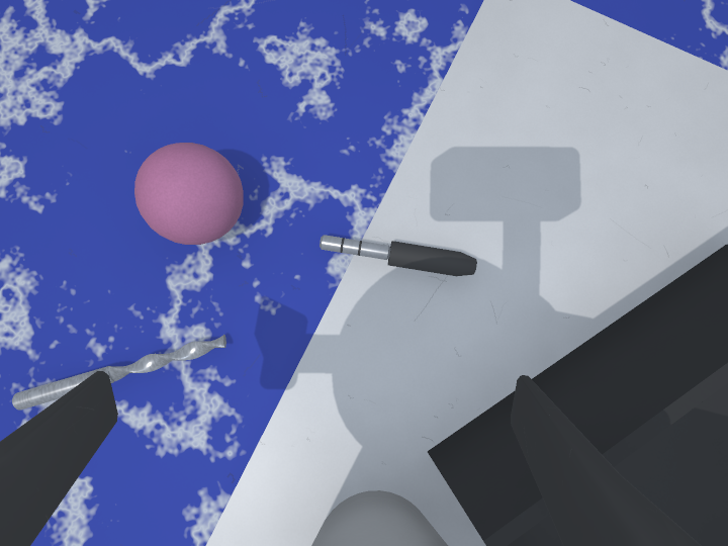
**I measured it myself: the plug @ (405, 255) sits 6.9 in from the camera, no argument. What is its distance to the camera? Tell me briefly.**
According to the information above, 6.9 in.

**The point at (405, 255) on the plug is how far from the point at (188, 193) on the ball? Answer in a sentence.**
It comes to 3.4 in.

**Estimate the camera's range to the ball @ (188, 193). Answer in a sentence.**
That's 5.9 in.

